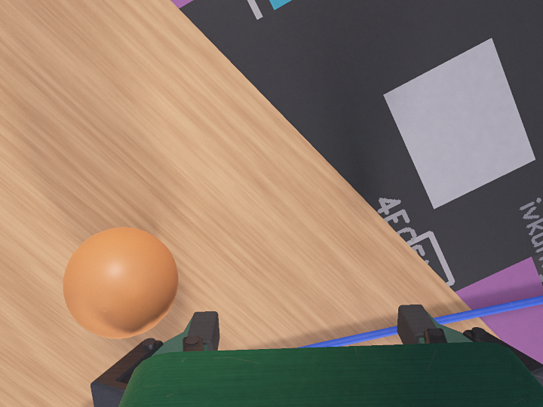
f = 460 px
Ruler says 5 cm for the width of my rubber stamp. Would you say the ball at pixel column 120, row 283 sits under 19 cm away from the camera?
yes
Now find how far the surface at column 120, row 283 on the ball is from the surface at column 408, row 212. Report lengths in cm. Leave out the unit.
12
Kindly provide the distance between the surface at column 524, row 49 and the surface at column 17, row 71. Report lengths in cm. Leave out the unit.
20
